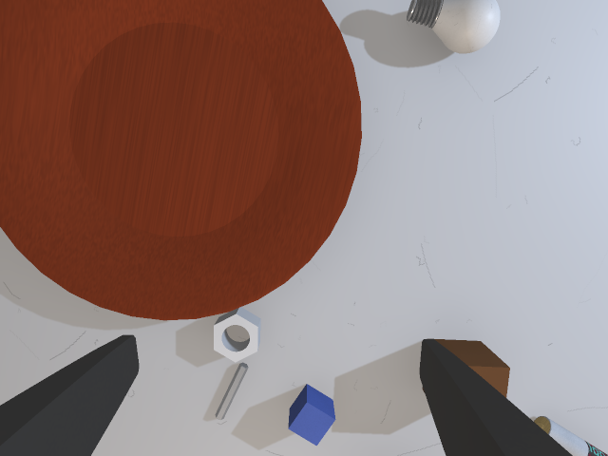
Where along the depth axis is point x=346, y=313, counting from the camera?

229 mm from the camera.

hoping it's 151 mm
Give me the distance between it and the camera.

Estimated at 229 mm.

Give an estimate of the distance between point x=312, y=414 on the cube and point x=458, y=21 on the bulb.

Just about 224 mm.

